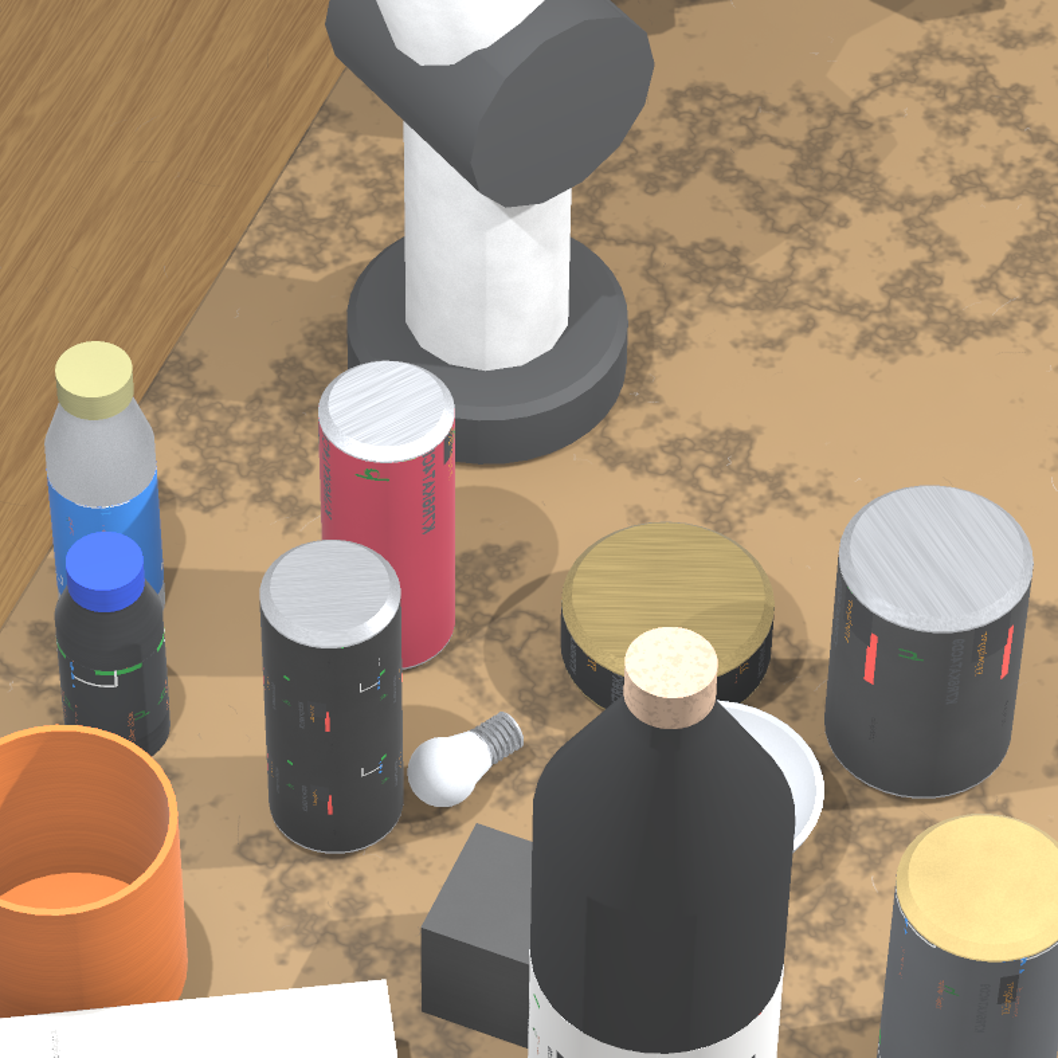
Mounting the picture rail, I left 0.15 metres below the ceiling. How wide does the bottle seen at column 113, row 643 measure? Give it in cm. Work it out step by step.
Depth ≈ 195.6 cm
Edge pixels: (58, 649), (164, 641)
Size in the image = √((164 − 58)² + (649 − 641)²) = 106 px
Focal length ≈ 5030 px
Physical size = depth × size in the image / focal length = 195.6 × 106 / 5030 = 4.1 cm
